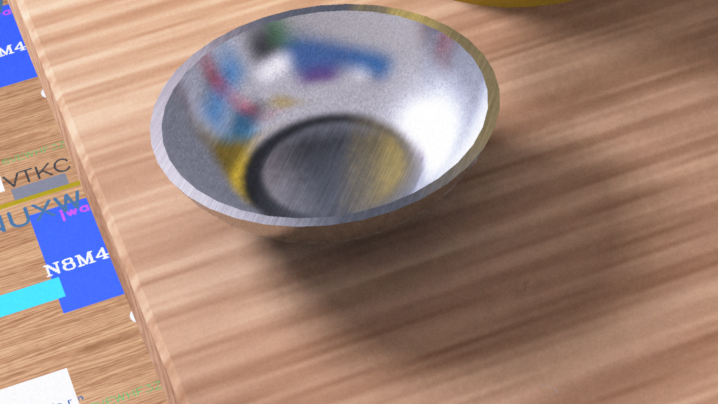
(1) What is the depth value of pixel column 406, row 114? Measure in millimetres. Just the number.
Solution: 485
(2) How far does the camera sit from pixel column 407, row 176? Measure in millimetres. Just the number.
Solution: 469
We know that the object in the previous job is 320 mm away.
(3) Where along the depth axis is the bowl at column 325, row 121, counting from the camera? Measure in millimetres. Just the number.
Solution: 489
